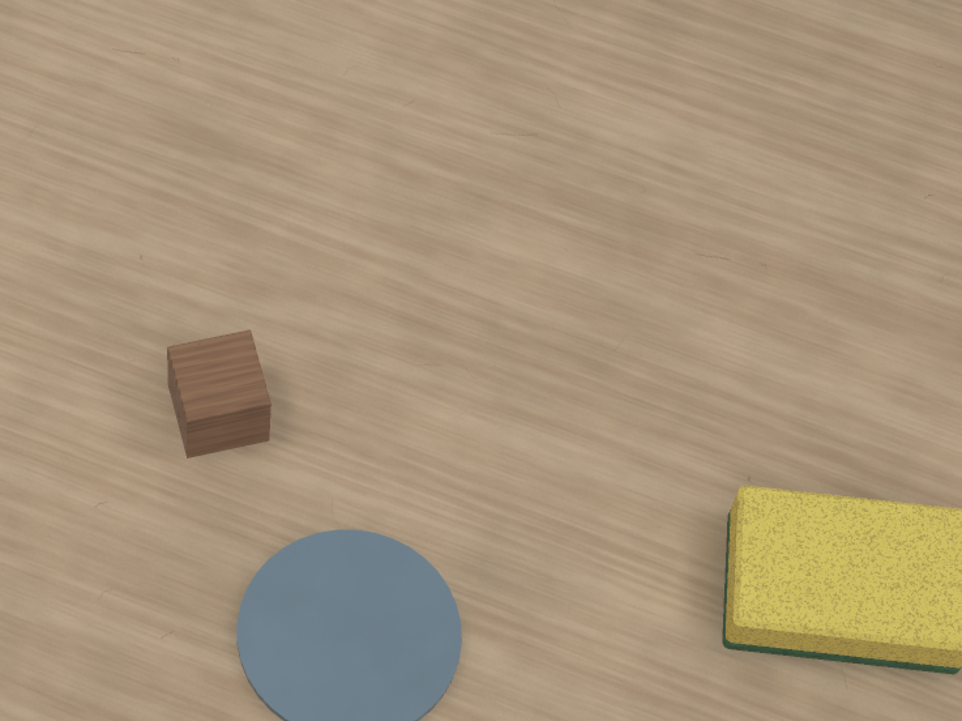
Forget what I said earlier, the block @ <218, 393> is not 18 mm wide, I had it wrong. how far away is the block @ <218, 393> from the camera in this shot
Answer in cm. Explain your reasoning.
Actual size ≈ 3.7 cm
Endpoints: (173, 403), (264, 384)
Size in the image = √((264 − 173)² + (403 − 384)²) = 93 px
Focal length ≈ 2730 px
Distance from the camera = focal length × actual size / size in the image = 2730 × 3.7 / 93 = 108.6 cm
